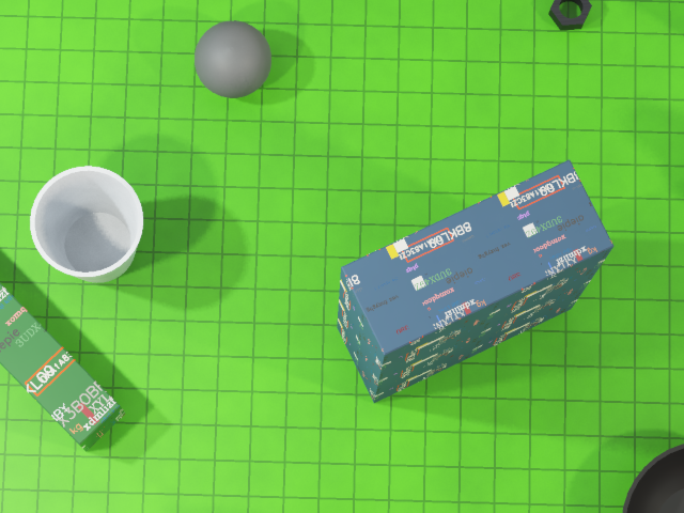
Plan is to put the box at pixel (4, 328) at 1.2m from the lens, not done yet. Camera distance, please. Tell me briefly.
Depth: 1.53m.
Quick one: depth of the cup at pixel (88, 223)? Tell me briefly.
1.59m or so.
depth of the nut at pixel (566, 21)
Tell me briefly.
Close to 1.61m.
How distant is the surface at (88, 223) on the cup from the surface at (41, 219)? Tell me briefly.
roughly 0.07m
